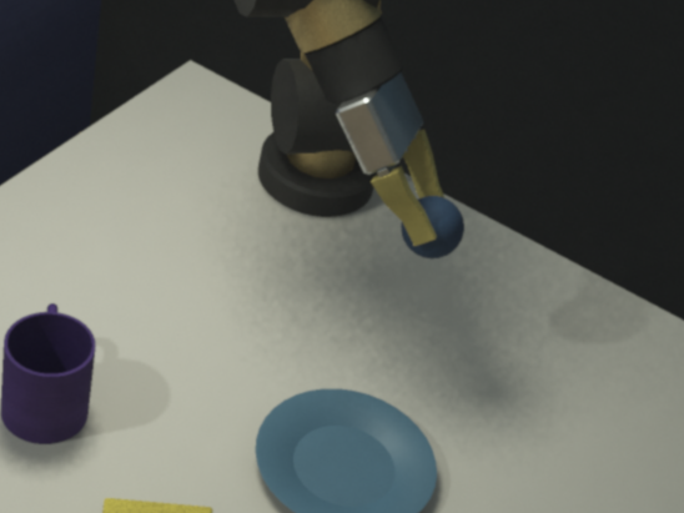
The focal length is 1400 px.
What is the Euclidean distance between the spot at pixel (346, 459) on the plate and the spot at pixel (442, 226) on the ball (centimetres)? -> The Euclidean distance from the spot at pixel (346, 459) on the plate to the spot at pixel (442, 226) on the ball measures 22.9 cm.
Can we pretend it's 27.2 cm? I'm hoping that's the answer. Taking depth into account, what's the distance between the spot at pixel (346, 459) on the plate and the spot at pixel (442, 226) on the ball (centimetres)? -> Taking depth into account, the spot at pixel (346, 459) on the plate and the spot at pixel (442, 226) on the ball are 22.9 cm apart.
